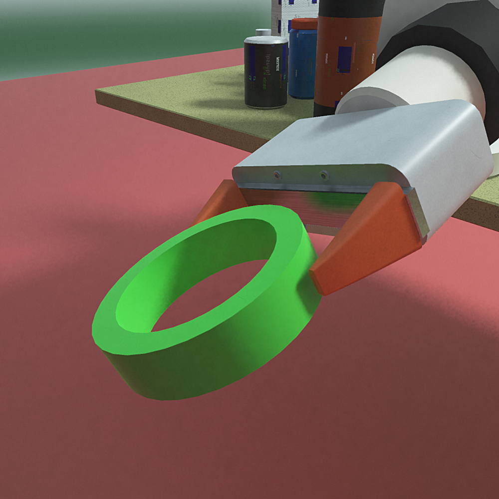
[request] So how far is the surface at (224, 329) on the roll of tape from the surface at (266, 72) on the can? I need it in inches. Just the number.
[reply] 29.3
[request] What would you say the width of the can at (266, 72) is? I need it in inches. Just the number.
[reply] 2.9
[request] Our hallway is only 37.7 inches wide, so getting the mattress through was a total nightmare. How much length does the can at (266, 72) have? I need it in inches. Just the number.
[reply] 4.6
